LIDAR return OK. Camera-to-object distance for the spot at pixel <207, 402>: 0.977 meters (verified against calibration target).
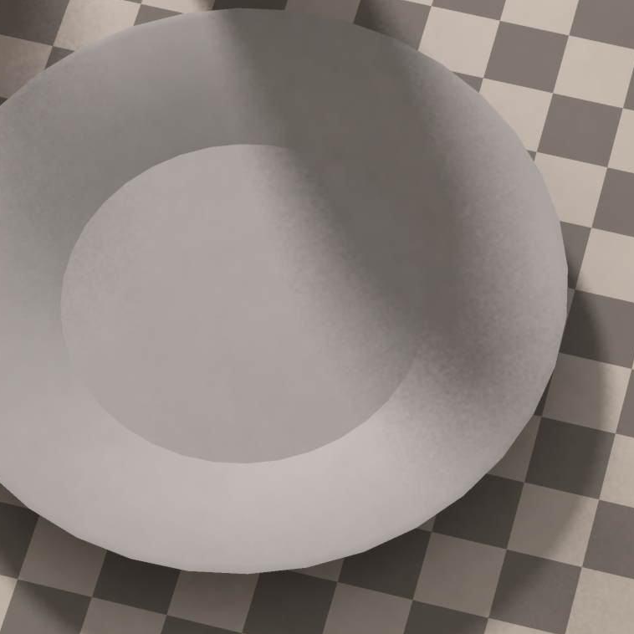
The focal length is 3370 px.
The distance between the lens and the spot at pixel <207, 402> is 0.977 meters.
